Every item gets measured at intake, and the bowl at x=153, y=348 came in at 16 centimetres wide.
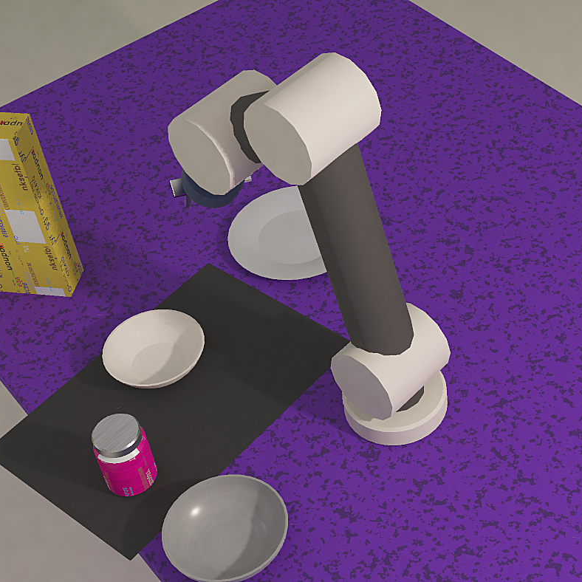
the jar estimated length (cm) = 12
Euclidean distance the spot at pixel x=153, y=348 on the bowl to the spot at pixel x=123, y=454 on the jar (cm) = 30
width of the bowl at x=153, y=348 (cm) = 16
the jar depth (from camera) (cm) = 185
